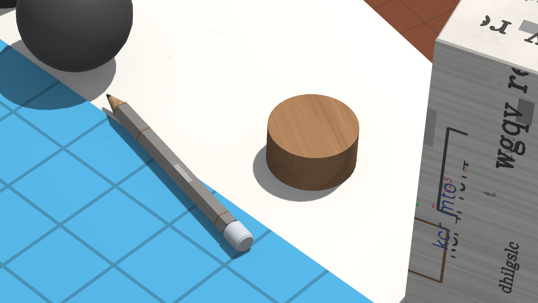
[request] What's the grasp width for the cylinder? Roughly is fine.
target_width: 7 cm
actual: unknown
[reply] 4 cm
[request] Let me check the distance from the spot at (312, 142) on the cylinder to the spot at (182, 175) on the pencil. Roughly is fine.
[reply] 6 cm
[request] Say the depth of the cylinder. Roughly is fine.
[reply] 102 cm
